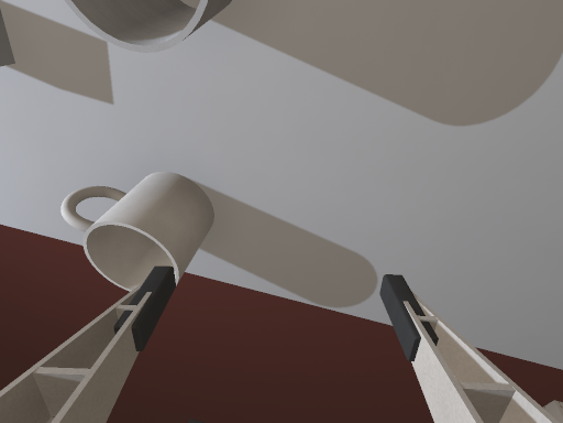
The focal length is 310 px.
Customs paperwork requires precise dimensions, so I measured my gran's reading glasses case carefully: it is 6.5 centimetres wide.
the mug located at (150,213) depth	23.3 centimetres
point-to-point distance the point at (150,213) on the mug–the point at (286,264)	14.7 centimetres
